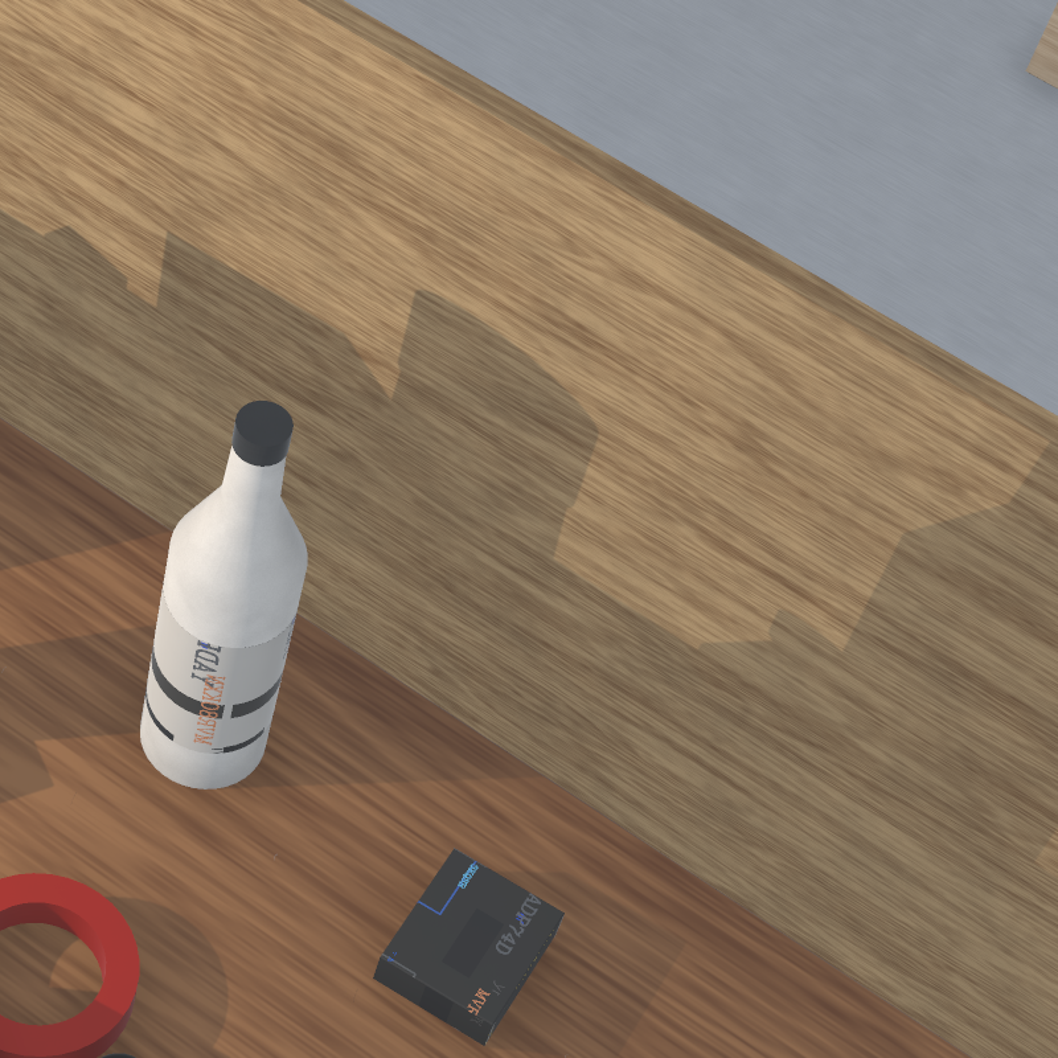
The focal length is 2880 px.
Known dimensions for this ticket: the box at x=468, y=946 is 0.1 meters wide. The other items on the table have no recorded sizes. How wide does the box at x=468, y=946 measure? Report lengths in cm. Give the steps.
Real span = 10.0 cm, as given
So the width is 10.0 cm.
